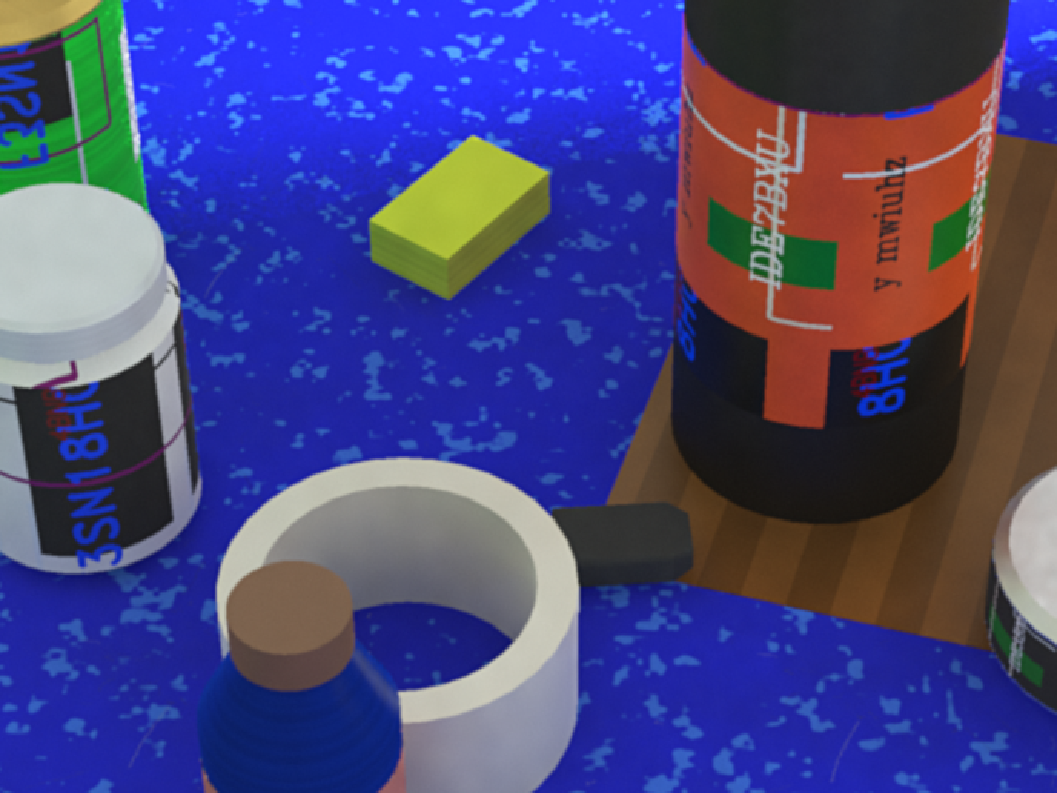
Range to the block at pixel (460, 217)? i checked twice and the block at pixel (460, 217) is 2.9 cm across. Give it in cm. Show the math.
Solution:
True size = 2.9 cm (given)
Edge pixels: (424, 174), (496, 258)
Apparent size = sqrt((496 - 424)^2 + (258 - 174)^2) = 111 px
Focal length ≈ 3160 px
Depth = focal length * true size / apparent size = 3160 * 2.9 / 111 = 82.6 cm
